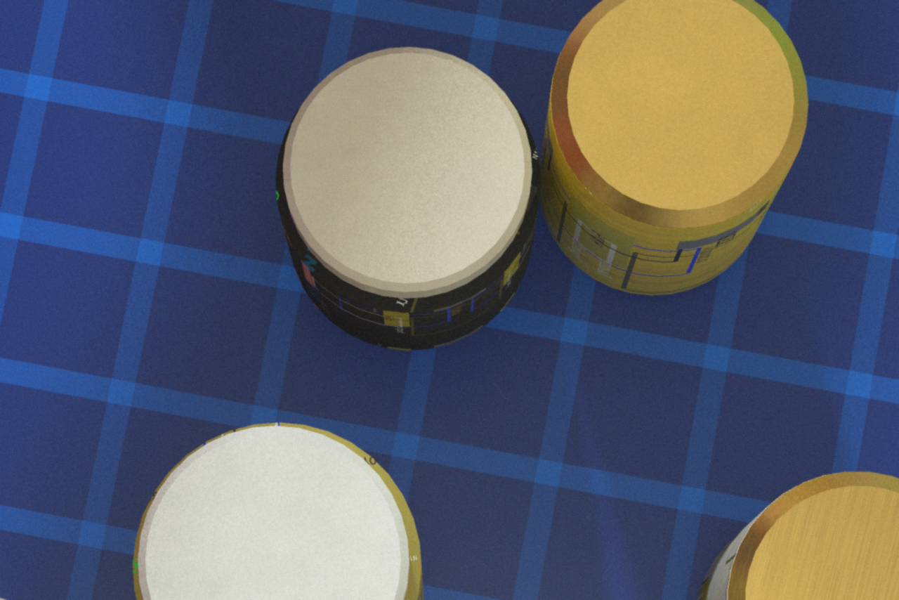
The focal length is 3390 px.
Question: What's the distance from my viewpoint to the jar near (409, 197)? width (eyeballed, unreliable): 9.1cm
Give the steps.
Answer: Real size ≈ 7.0 cm
Edge pixels: (284, 229), (539, 166)
Size in pixels = √((539 - 284)² + (229 - 166)²) = 263 px
Depth = focal length × real size / size in pixels = 3390 × 7.0 / 263 = 90.2 cm
